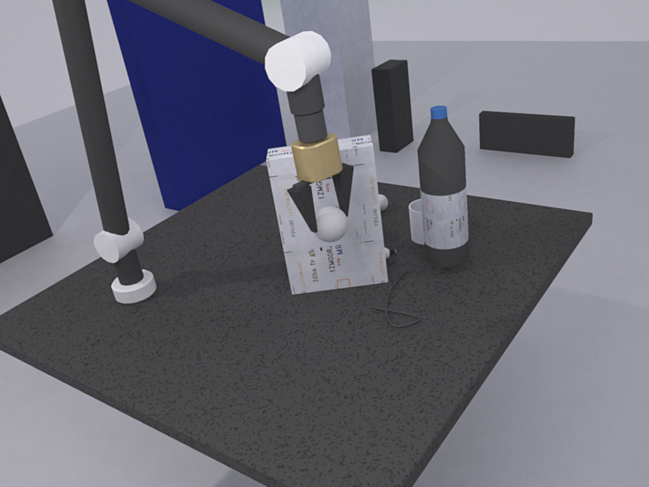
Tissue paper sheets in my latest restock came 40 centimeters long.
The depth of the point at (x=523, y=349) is 201 centimeters.
